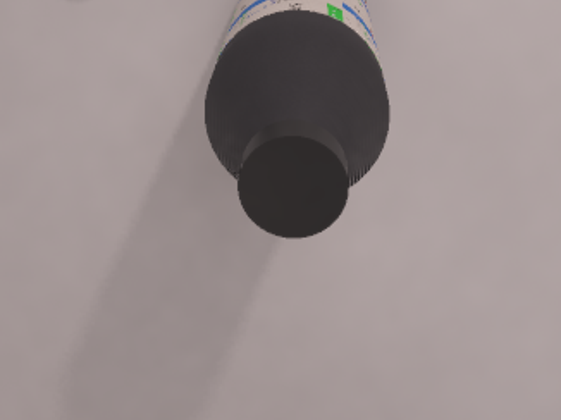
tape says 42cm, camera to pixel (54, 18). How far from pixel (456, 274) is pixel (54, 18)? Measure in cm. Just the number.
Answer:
23.8
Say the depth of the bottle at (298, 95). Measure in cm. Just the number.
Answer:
25.9
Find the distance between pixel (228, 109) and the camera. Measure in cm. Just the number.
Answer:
27.4
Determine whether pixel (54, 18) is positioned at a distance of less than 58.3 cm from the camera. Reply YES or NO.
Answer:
YES
